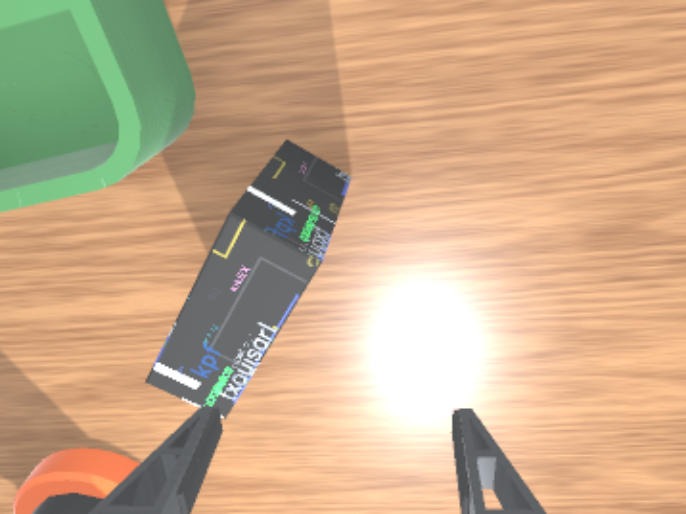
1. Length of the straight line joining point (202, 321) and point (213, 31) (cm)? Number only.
11.1
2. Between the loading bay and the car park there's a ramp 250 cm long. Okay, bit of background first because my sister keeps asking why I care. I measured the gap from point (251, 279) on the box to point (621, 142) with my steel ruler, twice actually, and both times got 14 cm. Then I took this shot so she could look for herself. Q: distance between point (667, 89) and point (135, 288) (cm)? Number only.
22.5
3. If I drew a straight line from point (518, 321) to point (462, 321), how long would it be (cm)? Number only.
2.4
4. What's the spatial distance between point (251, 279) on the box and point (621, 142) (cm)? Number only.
14
